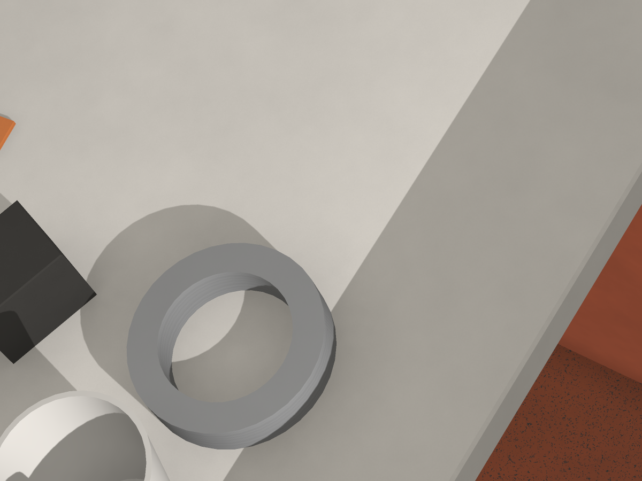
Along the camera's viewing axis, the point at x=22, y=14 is 1268 millimetres out.
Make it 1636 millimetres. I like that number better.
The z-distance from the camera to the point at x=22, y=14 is 1268 millimetres.
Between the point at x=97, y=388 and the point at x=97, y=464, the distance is 62 millimetres.
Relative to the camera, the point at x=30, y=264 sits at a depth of 1121 millimetres.
